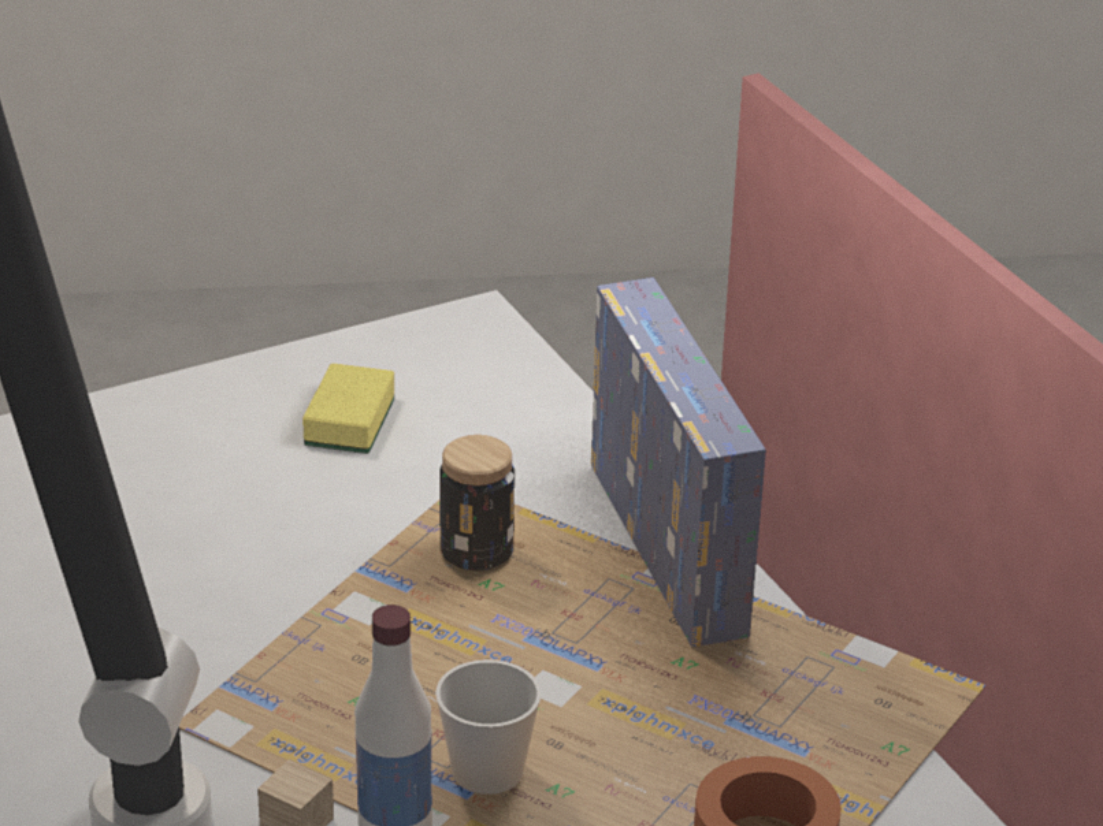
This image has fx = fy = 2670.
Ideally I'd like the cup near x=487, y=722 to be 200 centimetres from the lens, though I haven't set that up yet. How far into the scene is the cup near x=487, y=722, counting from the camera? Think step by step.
Real span ≈ 7.2 cm
Endpoints: (444, 727), (533, 727)
Apparent span = 533 - 444 = 89 px
Distance from the camera = focal length × real span / apparent span = 2670 × 7.2 / 89 = 216.0 cm
